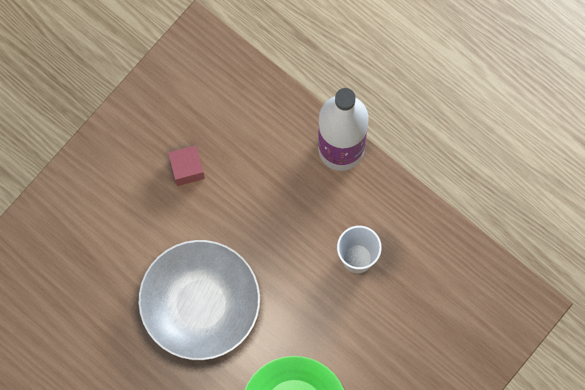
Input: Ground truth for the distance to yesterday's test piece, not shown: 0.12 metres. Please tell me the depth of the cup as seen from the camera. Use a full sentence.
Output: The camera is separated from the cup by 2.69 metres.
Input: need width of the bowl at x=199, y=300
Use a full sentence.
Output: The width across the bowl at x=199, y=300 works out to 0.19 metres.
